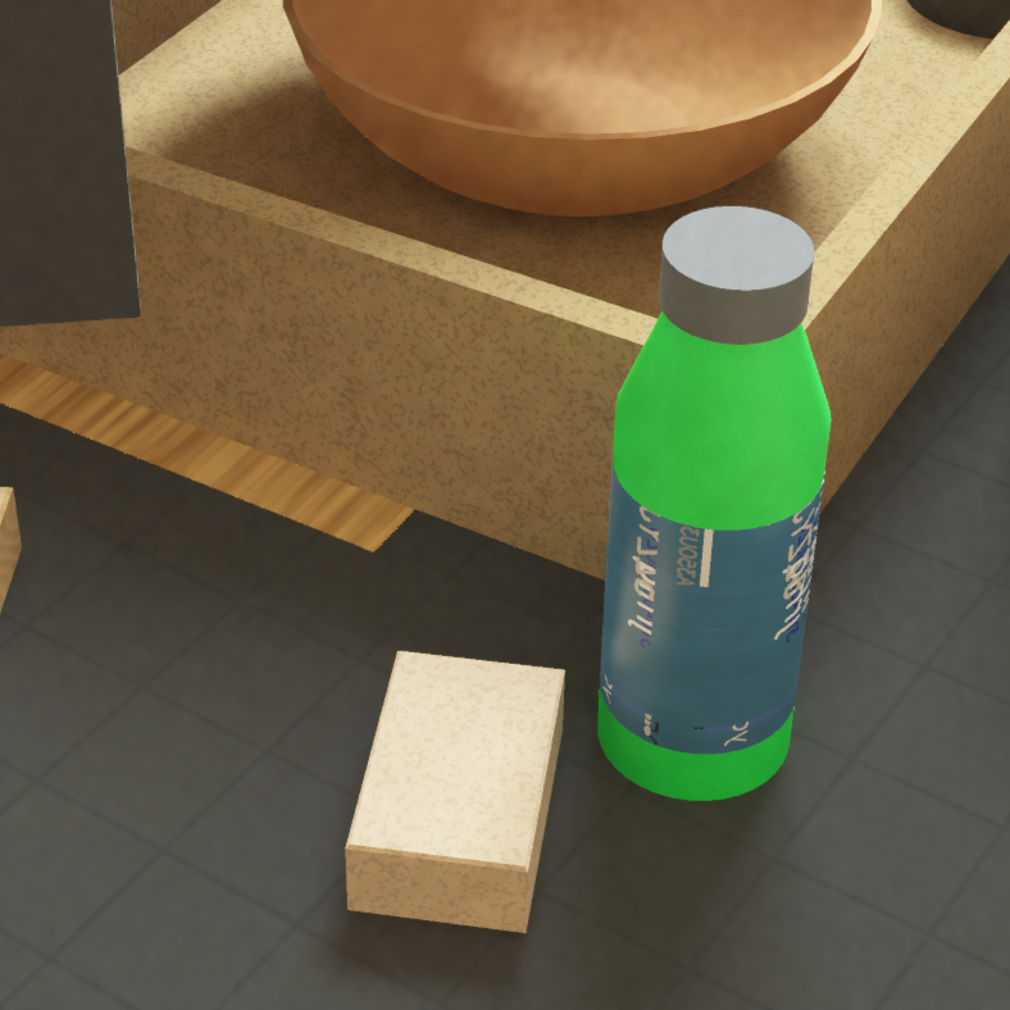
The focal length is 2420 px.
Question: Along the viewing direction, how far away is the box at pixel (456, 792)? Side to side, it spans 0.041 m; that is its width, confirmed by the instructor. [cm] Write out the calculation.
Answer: Physical span ≈ 4.1 cm (from the question)
Endpoints: (365, 773), (548, 806)
Span in pixels = √((548 − 365)² + (806 − 773)²) = 186 px
Depth = focal length × physical span / span in pixels = 2420 × 4.1 / 186 = 53.3 cm
